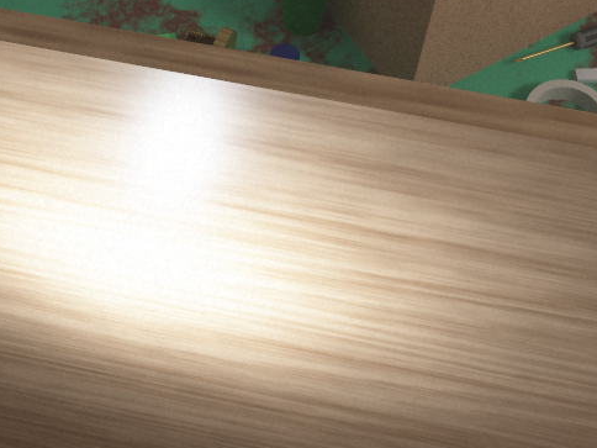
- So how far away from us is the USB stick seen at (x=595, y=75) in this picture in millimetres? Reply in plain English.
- Relative to the camera, the USB stick seen at (x=595, y=75) sits at a depth of 1141 mm.
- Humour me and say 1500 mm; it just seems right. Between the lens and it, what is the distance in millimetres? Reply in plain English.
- Along the camera's viewing axis, the USB stick seen at (x=595, y=75) is 1141 mm out.
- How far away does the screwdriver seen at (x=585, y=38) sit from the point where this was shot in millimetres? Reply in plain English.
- The distance between the lens and the screwdriver seen at (x=585, y=38) is 1154 mm.
